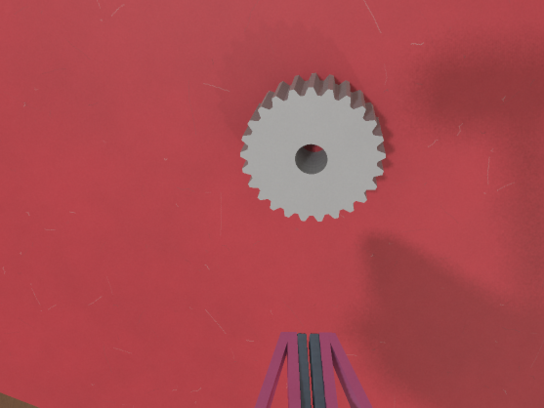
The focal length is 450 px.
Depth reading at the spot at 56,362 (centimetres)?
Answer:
27.9cm.
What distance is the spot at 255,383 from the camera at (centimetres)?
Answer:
26.3cm.
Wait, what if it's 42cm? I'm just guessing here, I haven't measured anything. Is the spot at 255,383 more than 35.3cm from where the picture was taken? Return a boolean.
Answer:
False
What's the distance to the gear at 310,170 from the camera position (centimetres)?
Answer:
17.3cm.
